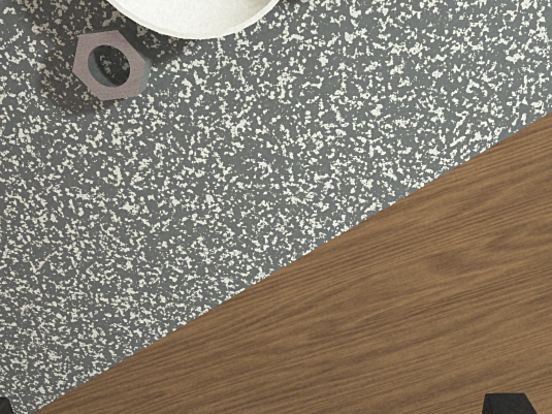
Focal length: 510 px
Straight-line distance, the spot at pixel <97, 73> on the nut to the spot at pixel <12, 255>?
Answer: 16.6 cm
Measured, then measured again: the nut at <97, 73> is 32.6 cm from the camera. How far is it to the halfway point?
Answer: 16.3 cm
